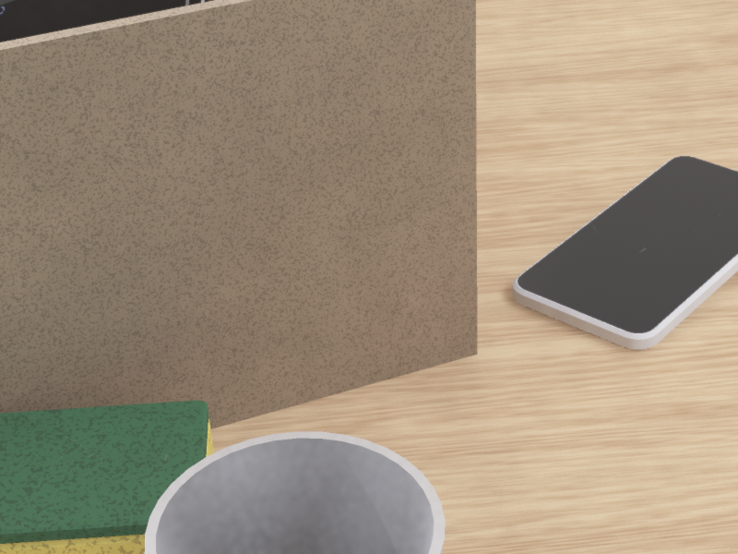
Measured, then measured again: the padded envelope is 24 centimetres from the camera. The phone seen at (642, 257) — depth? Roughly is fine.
66 centimetres
